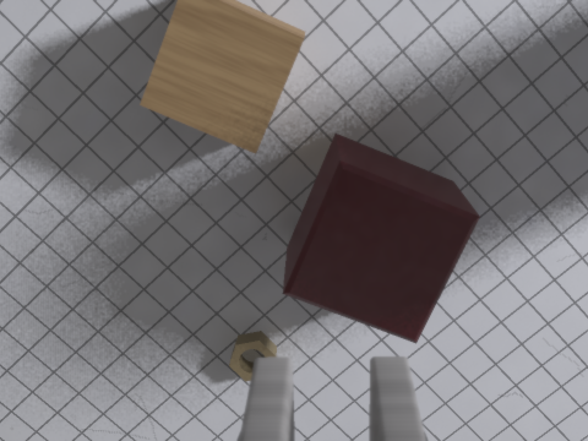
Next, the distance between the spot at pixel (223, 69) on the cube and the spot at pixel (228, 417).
11.8 centimeters
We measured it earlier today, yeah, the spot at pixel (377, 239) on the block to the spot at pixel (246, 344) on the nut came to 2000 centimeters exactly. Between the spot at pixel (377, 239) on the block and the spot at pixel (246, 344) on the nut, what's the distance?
About 6.5 centimeters, going by the photo. Is 2000 centimeters a typo?
